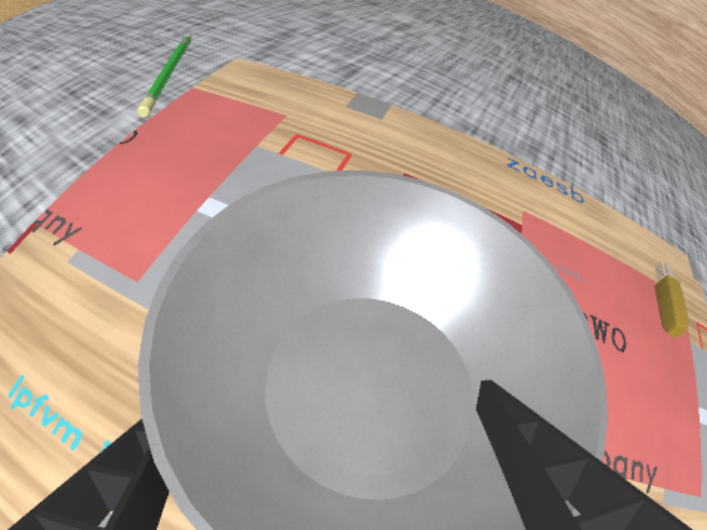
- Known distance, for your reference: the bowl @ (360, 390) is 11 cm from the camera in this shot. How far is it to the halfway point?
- 5.5 cm.
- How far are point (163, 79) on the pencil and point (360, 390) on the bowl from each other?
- 19 cm.
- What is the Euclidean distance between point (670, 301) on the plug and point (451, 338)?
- 13.1 cm.
